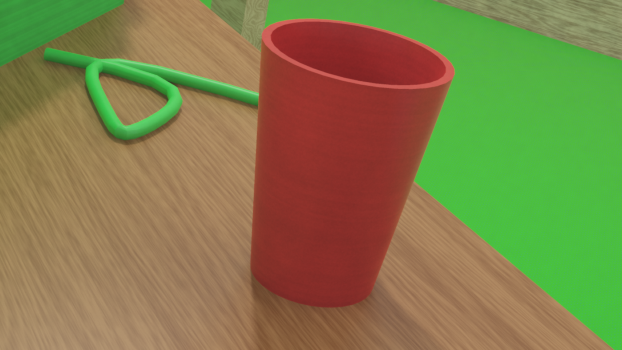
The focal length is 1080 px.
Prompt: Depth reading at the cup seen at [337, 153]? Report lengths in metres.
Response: ~0.348 m

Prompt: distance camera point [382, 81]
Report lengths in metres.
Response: ~0.395 m

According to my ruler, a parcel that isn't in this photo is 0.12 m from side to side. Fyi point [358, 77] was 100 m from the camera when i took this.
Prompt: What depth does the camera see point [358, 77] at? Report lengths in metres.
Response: Roughly 0.398 m. The 100 m figure must have the wrong number or unit.

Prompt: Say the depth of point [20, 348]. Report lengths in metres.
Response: ~0.327 m

